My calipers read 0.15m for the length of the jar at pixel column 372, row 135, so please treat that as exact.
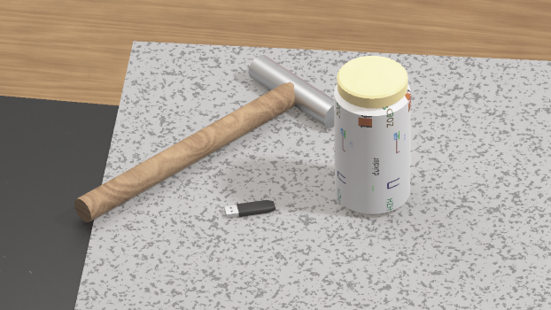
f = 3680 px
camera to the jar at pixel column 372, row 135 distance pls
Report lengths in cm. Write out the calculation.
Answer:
True size = 15.0 cm (given)
Opposite edges: (372, 56), (372, 214)
Size in pixels = 214 - 56 = 158 px
Depth = focal length * true size / size in pixels = 3680 * 15.0 / 158 = 349.4 cm
